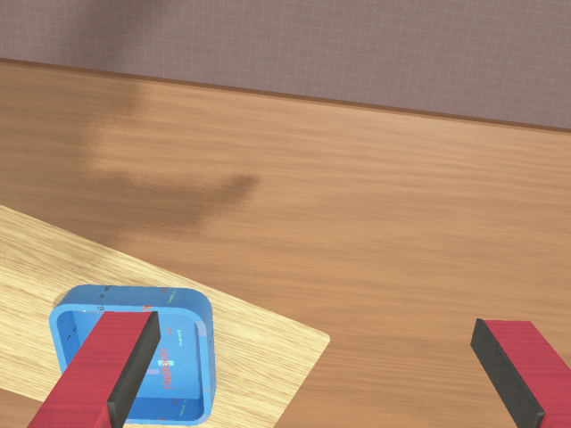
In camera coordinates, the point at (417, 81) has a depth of 107.9 cm.
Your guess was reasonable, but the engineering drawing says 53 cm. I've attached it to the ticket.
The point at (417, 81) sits 53 cm from the camera.
